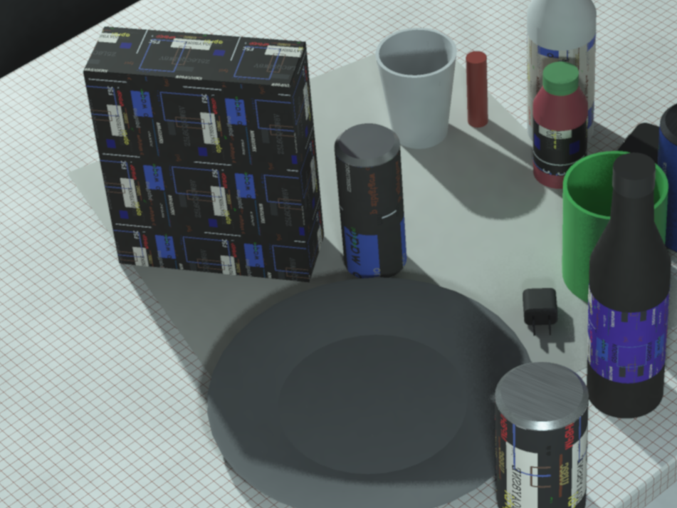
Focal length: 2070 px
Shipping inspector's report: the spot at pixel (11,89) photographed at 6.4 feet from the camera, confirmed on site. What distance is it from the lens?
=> 6.4 feet
